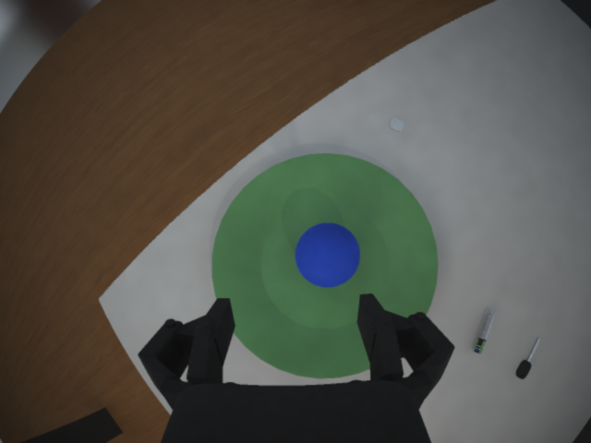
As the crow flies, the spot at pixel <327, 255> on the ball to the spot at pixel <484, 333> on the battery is 0.2 m.
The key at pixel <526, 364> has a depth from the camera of 0.19 m.
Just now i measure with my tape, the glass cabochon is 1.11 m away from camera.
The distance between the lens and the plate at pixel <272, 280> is 0.25 m.
